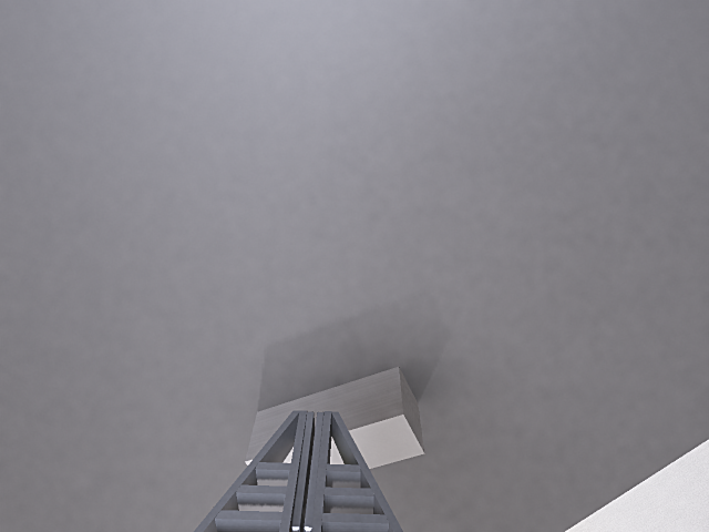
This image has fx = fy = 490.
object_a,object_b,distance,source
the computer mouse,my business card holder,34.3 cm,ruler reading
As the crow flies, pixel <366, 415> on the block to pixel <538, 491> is 13.8 cm.
